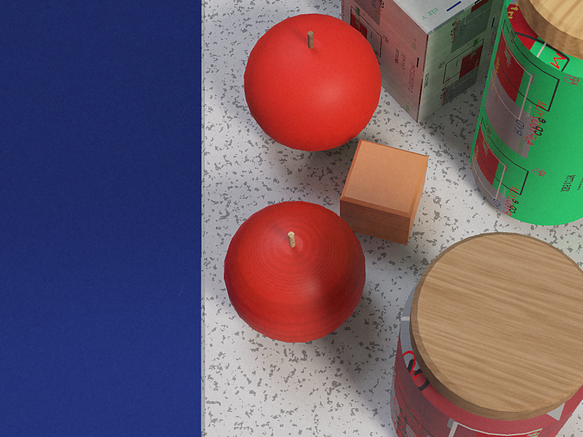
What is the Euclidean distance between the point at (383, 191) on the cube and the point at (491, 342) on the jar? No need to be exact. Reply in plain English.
The straight-line distance between the point at (383, 191) on the cube and the point at (491, 342) on the jar is 13 cm.
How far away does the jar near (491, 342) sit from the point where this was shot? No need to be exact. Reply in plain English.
In camera coordinates, the jar near (491, 342) has a depth of 36 cm.
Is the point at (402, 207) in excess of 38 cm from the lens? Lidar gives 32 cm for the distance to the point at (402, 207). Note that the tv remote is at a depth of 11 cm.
no
